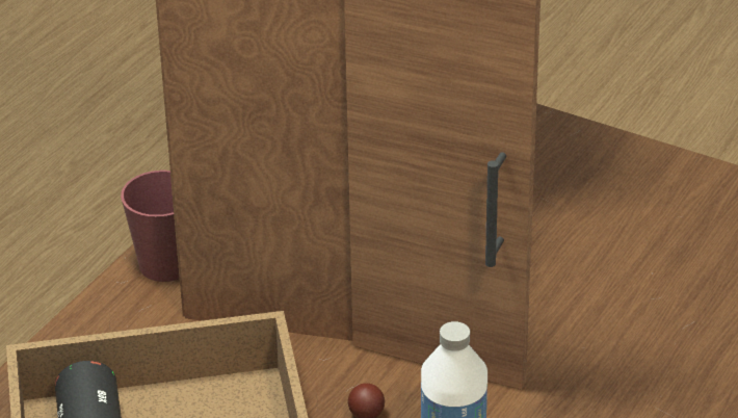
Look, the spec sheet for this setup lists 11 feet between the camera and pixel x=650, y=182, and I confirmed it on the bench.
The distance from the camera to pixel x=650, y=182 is 11 feet.
